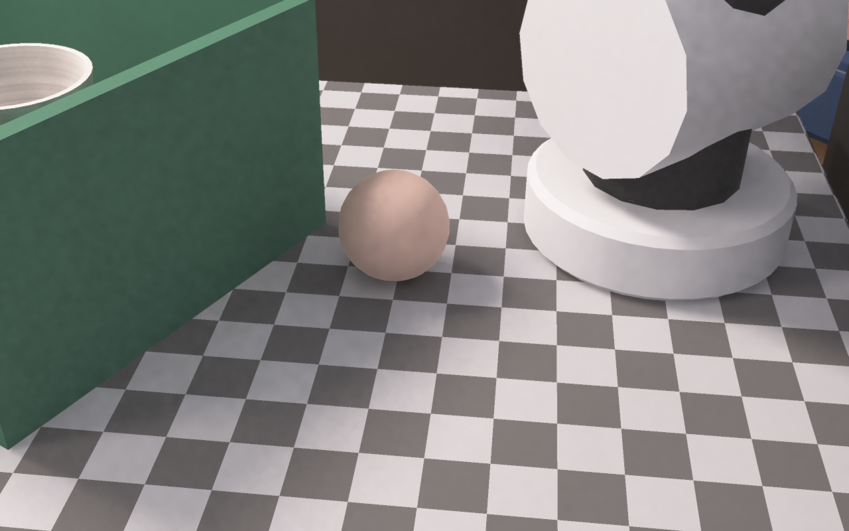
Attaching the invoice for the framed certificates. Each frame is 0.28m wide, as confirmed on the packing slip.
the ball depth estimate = 0.45m
